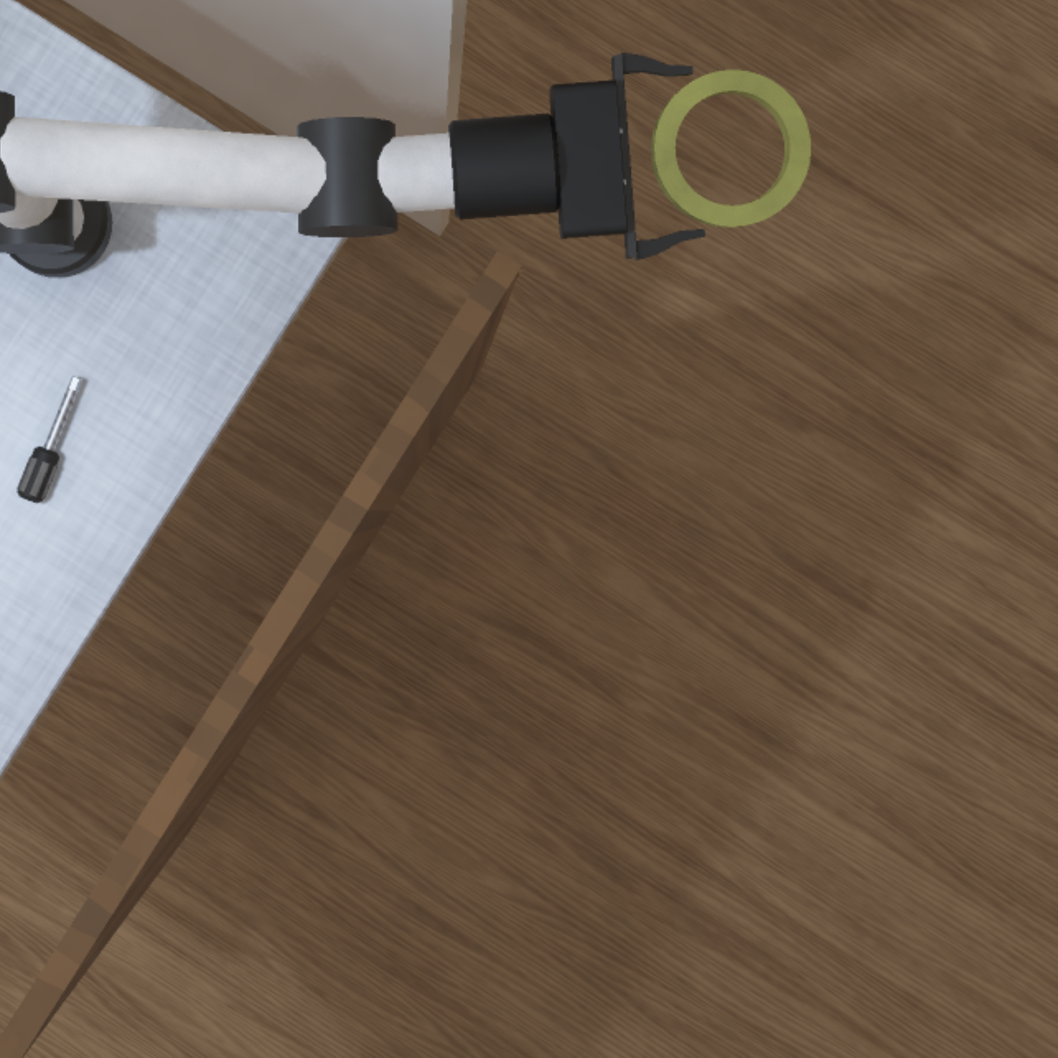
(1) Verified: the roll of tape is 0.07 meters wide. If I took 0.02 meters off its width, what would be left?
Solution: 0.05 meters
